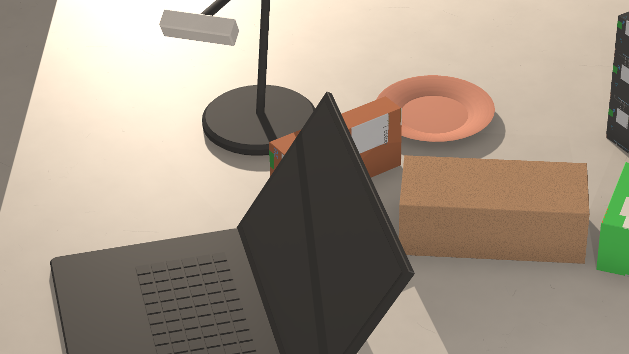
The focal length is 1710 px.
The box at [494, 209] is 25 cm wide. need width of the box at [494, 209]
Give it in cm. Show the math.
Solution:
Actual span = 25.0 cm (as stated)
Answer: 25.0 cm
